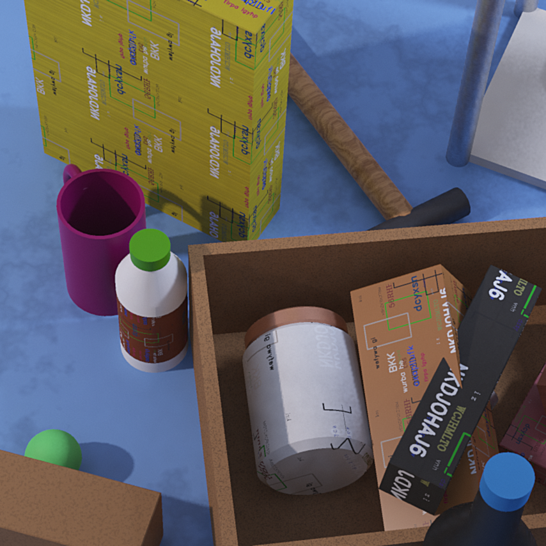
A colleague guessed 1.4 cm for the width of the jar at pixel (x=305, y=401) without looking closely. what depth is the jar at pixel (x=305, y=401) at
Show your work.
Actual span ≈ 8.7 cm
Edge pixels: (249, 408), (363, 392)
Apparent span = √((363 - 249)² + (408 - 392)²) = 115 px
Focal length ≈ 1610 px
Distance = focal length · actual span / apparent span = 1610 · 8.7 / 115 = 121.8 cm
